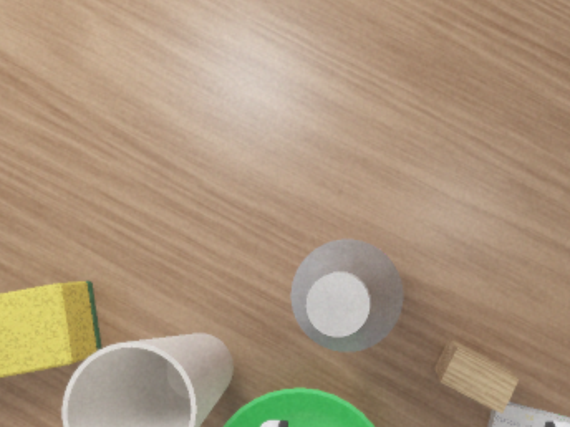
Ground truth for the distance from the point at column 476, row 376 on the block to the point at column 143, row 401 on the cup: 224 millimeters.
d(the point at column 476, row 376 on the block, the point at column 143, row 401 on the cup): 224 millimeters.
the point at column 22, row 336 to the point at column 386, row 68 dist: 320 millimeters.
